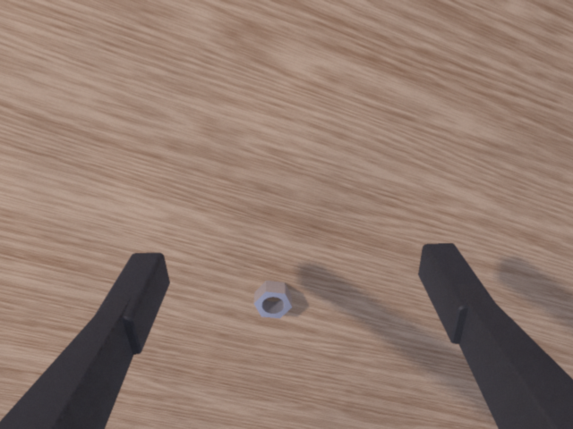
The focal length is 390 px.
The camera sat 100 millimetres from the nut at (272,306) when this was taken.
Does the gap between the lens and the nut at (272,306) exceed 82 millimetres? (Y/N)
Y

